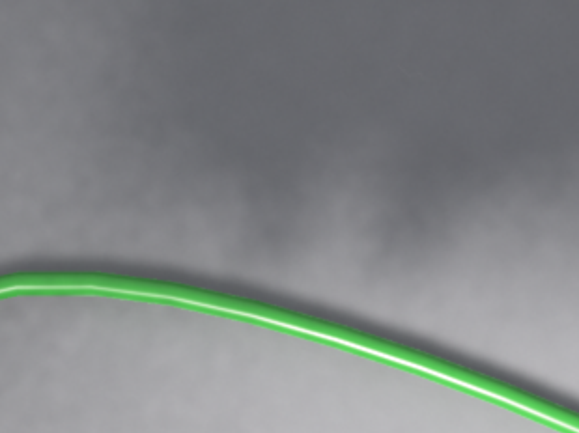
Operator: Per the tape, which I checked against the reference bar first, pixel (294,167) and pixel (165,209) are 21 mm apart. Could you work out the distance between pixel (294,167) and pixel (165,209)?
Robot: 21 mm.
